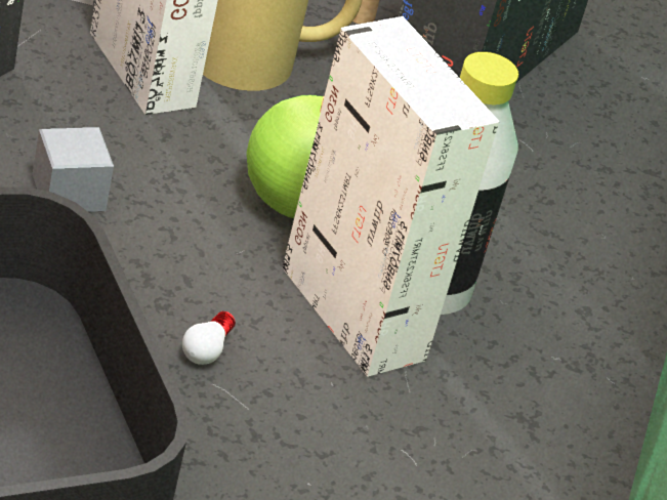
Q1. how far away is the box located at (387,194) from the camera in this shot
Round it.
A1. Approximately 1.3 m

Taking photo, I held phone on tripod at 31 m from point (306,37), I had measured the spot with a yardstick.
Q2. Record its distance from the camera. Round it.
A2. It looks closer to 1.5 m, so I'd double-check that 31 m.

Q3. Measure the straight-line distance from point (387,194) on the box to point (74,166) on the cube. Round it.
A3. Approximately 0.2 m

